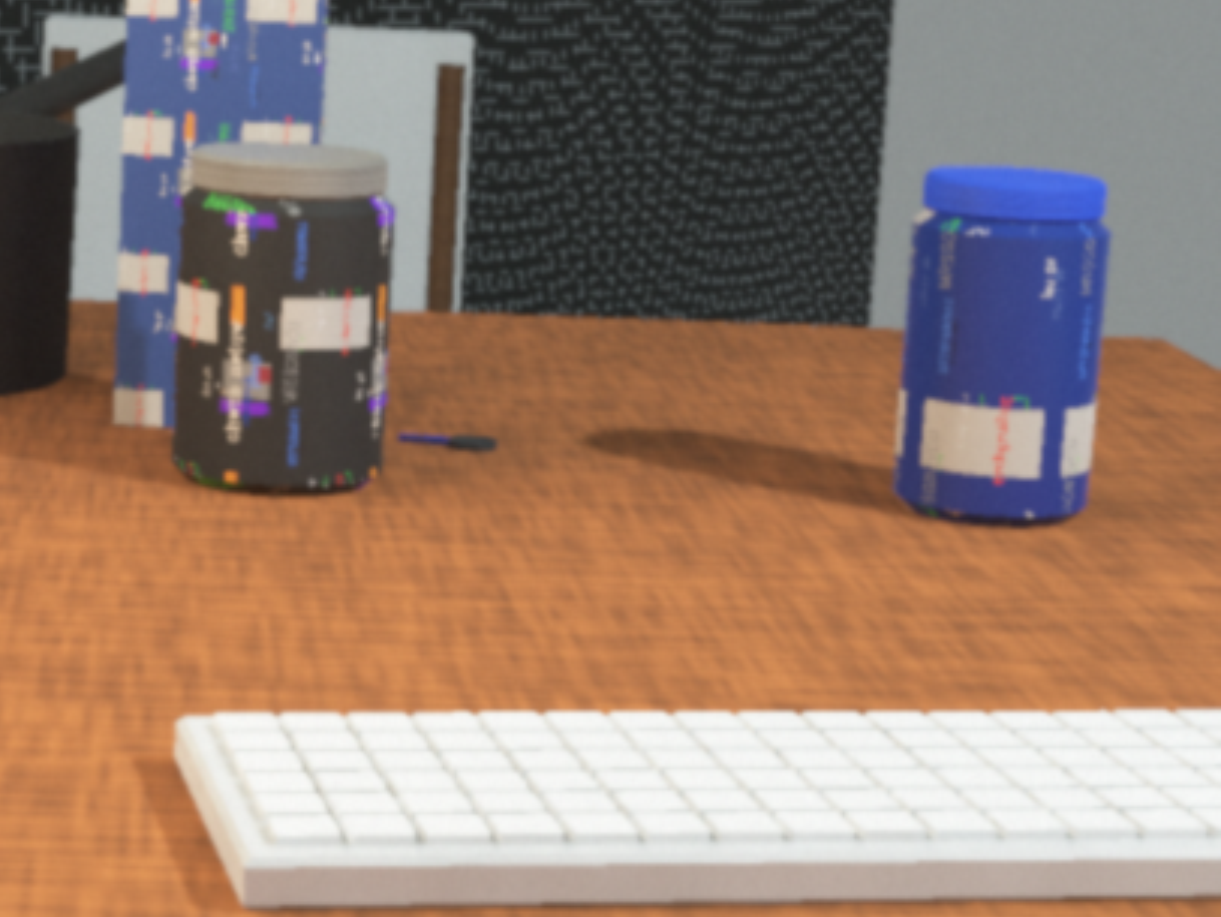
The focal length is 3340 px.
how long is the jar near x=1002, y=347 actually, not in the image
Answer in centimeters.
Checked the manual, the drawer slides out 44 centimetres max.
14 centimetres
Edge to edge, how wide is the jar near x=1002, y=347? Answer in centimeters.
7 centimetres
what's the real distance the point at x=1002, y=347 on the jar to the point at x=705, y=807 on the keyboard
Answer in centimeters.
48 centimetres
